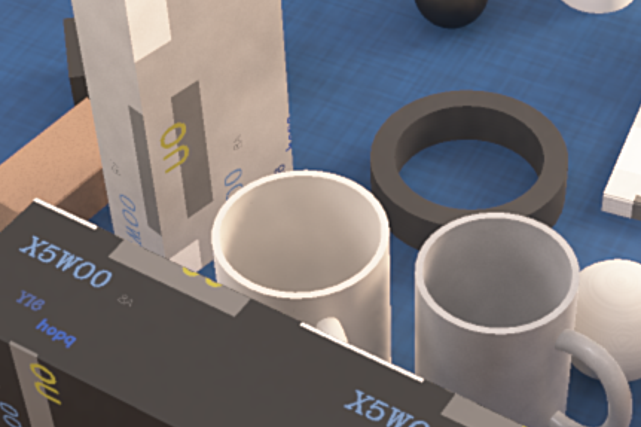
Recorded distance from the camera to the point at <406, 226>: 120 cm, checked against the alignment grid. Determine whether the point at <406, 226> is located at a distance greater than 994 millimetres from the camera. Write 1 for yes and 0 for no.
1

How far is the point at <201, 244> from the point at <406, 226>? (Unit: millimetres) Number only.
140

